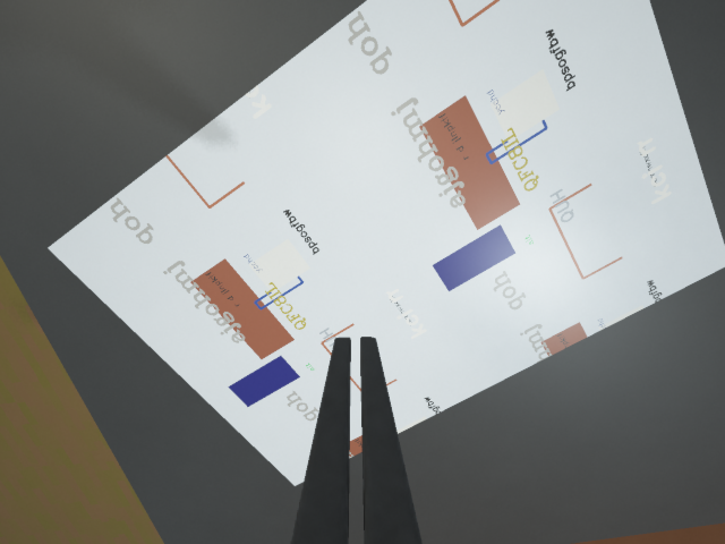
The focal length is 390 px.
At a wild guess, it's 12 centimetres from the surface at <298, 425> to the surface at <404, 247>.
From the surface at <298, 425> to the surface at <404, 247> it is 14 centimetres.
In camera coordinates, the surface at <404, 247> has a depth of 21 centimetres.
